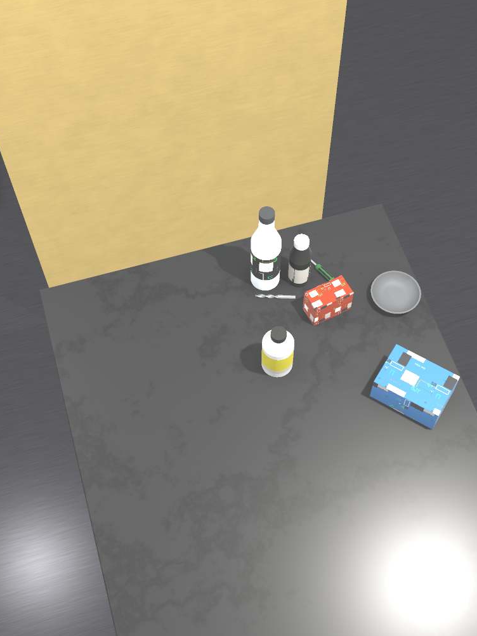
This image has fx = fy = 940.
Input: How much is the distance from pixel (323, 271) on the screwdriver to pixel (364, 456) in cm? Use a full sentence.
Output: Taking depth into account, pixel (323, 271) on the screwdriver and pixel (364, 456) are 40 centimetres apart.
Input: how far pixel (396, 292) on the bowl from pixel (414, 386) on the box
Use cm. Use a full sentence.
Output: Taking depth into account, pixel (396, 292) on the bowl and pixel (414, 386) on the box are 25 centimetres apart.
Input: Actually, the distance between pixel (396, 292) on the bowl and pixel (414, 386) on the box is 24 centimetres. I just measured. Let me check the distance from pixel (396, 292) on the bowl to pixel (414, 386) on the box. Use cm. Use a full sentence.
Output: The distance from pixel (396, 292) on the bowl to pixel (414, 386) on the box is 24 centimetres.
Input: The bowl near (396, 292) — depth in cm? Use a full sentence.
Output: The distance from the camera to the bowl near (396, 292) is 186 centimetres.
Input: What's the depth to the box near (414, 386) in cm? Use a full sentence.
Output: The camera sees the box near (414, 386) at a depth of 169 centimetres.
